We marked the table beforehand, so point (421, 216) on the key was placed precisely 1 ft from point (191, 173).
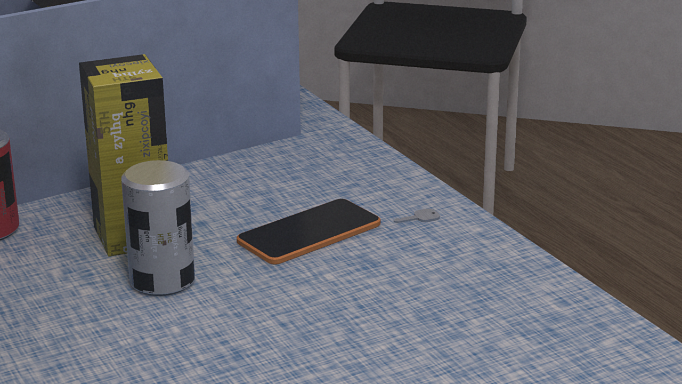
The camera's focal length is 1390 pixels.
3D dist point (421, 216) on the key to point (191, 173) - 1 ft
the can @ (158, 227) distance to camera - 4.6 ft
